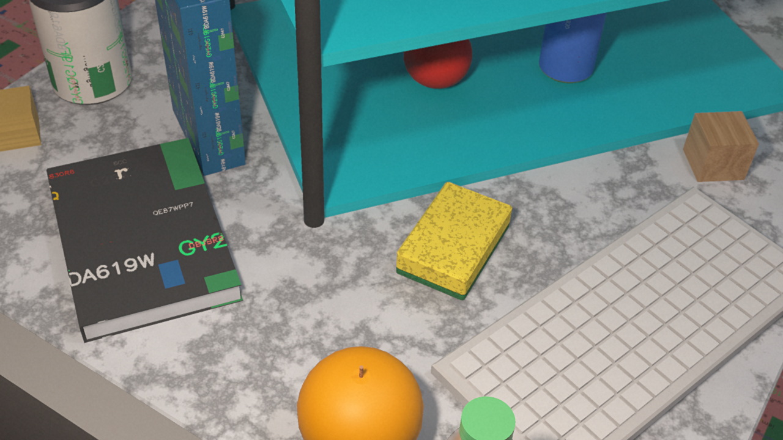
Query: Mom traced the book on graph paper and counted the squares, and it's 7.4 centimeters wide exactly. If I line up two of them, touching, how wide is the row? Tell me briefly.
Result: It works out to 14.8 centimeters.
